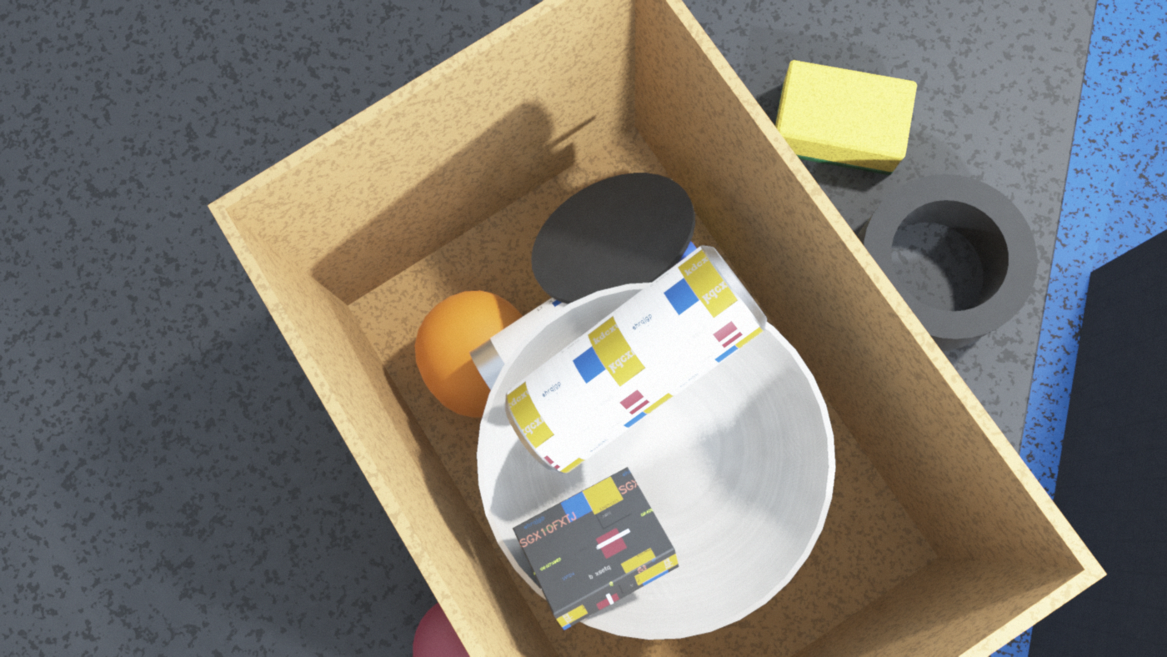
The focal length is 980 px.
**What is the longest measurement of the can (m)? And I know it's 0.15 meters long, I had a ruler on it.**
You said it's 0.15 m.

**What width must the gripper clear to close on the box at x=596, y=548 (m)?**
0.077 m wide.

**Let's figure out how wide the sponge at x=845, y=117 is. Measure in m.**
0.101 m wide.

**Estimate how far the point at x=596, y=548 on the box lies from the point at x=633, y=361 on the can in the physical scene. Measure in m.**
0.114 m

